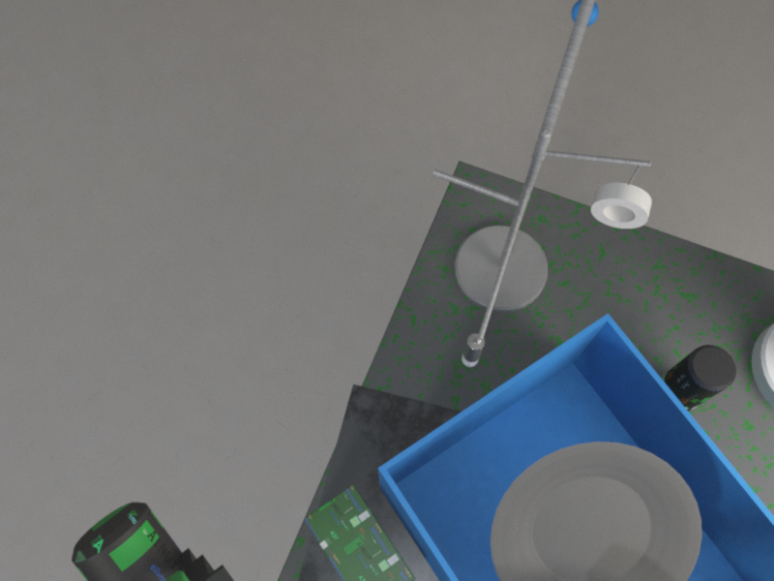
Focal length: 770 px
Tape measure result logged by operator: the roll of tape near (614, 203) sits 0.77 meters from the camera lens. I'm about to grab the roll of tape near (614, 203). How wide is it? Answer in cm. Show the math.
Depth ≈ 77.0 cm (your figure)
Edges: (593, 198), (649, 212)
Size in pixels = √((649 - 593)² + (212 - 198)²) = 58 px
Physical size = depth × size in pixels / focal length = 77.0 × 58 / 770 = 5.8 cm
